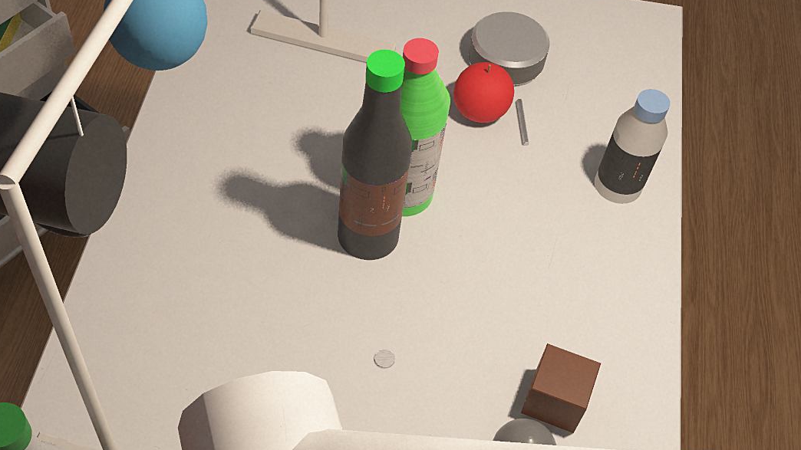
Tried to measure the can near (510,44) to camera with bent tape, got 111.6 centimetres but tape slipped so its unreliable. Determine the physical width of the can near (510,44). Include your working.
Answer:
Depth ≈ 108.8 cm
Edges: (473, 28), (545, 61)
Size in pixels = √((545 - 473)² + (61 - 28)²) = 79 px
Focal length ≈ 1010 px
Real size = depth · size in pixels / focal length = 108.8 · 79 / 1010 = 8.5 cm
